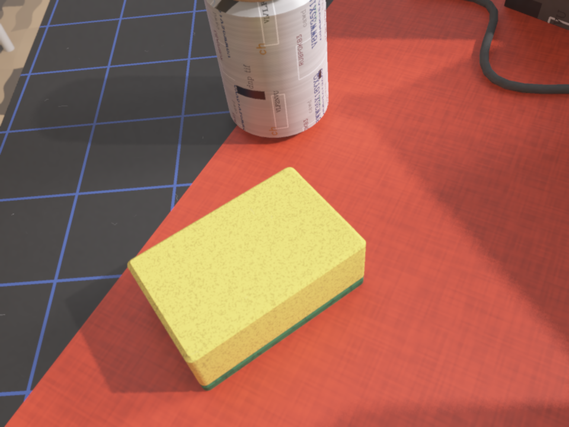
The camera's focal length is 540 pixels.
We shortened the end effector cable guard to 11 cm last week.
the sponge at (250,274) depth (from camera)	23.5 cm.
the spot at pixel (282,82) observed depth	29.3 cm.
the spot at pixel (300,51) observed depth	28.2 cm.
